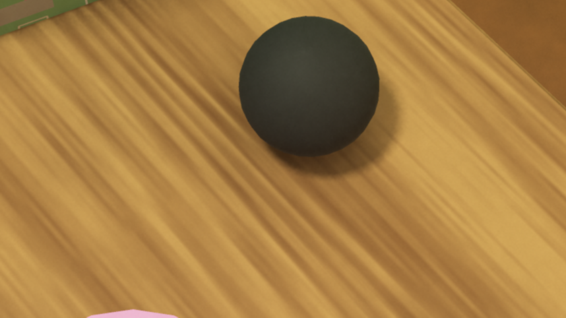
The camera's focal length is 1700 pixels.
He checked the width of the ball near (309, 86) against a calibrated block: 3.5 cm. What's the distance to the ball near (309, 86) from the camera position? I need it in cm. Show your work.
Actual size ≈ 3.5 cm (from the question)
Edge pixels: (239, 86), (378, 86)
Apparent size = 378 - 239 = 139 px
Distance = focal length * actual size / apparent size = 1700 * 3.5 / 139 = 42.8 cm
